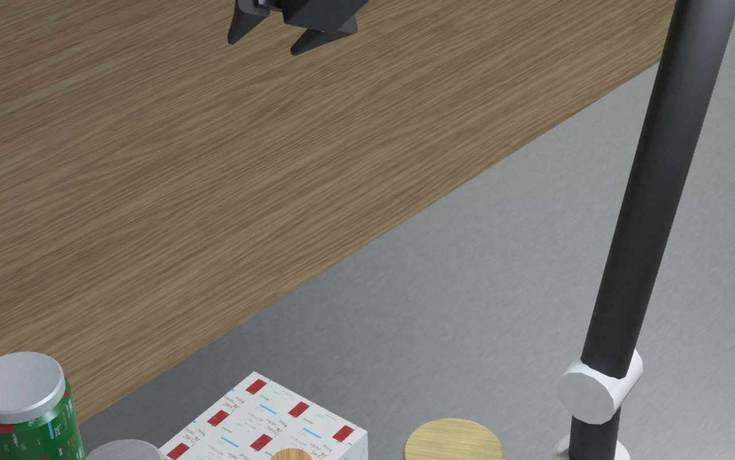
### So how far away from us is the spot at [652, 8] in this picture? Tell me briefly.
Approximately 151.3 inches.

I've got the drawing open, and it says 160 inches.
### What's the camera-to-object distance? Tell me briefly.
160 inches from the camera.

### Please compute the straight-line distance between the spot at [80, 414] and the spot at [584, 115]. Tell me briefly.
I get 52.1 inches.

